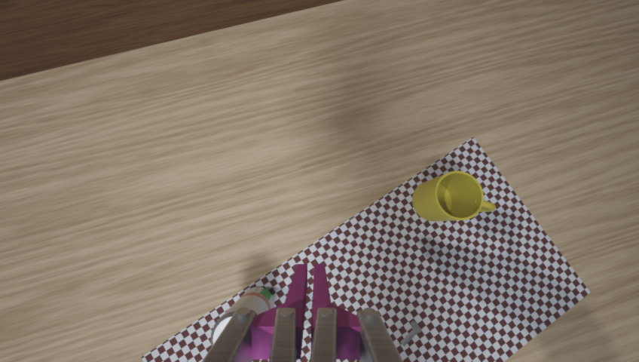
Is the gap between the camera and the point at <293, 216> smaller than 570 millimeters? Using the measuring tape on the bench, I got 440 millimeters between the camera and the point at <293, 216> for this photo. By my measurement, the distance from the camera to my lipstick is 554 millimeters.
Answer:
yes
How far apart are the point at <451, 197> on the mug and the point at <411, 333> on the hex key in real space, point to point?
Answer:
219 millimeters
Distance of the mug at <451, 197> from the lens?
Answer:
446 millimeters
